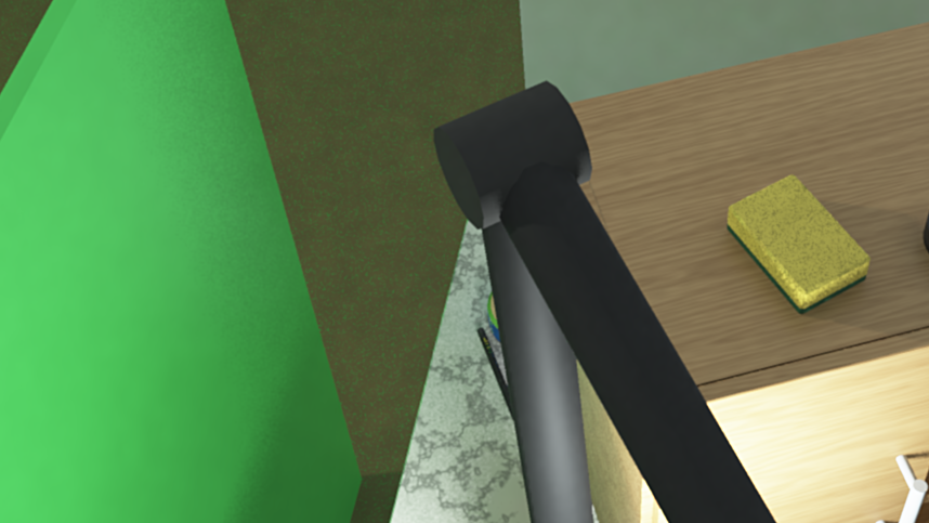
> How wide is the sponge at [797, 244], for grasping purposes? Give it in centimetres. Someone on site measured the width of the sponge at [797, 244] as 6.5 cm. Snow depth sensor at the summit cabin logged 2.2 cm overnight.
Using the given value, 6.5 cm.
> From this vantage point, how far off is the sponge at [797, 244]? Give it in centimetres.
100.7 cm from the camera.
